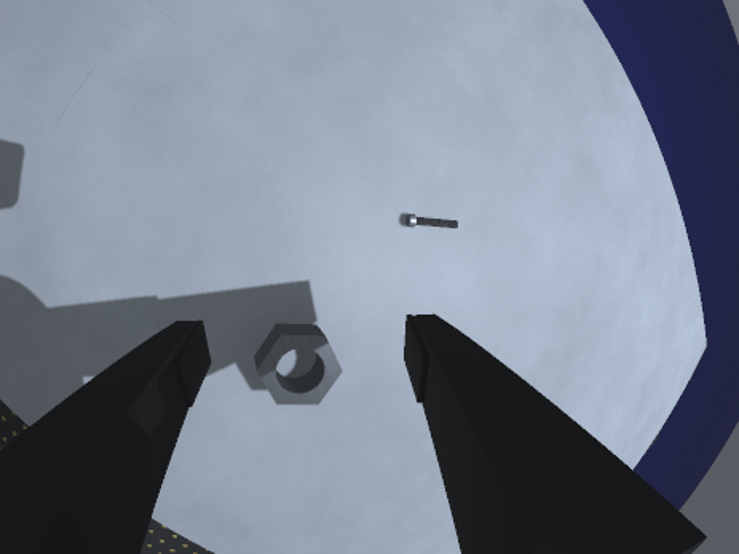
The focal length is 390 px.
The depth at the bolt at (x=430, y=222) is 18 cm.
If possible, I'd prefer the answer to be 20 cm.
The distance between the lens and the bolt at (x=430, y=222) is 18 cm.
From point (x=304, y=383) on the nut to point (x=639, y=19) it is 230 cm.
